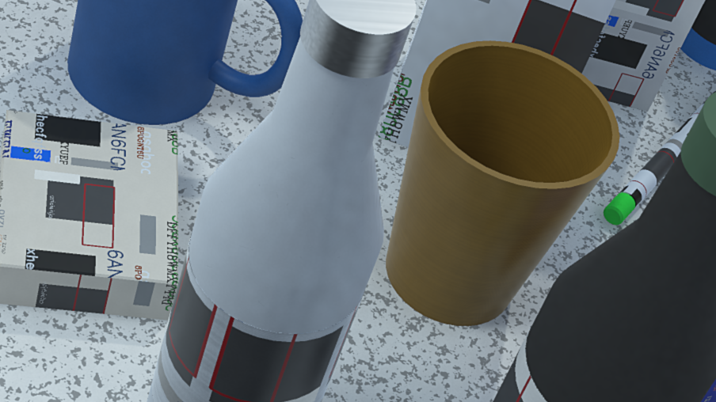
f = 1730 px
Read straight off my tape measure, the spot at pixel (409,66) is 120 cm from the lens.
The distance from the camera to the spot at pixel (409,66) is 120 cm.
